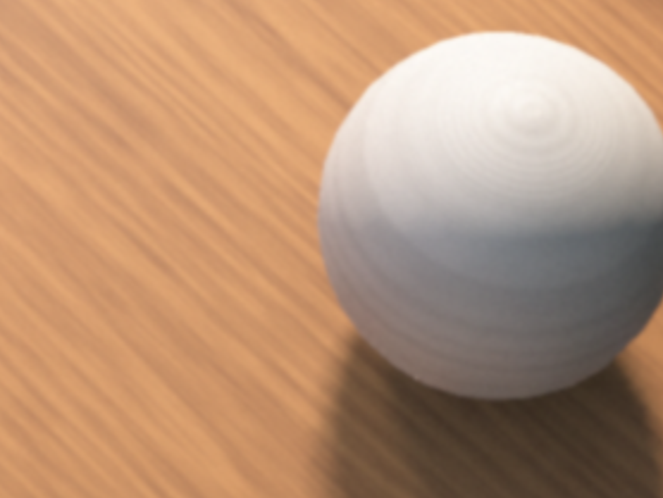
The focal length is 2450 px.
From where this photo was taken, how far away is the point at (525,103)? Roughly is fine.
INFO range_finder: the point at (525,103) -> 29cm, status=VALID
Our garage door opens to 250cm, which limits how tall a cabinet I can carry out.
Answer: 29cm
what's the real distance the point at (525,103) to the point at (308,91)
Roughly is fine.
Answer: 6cm
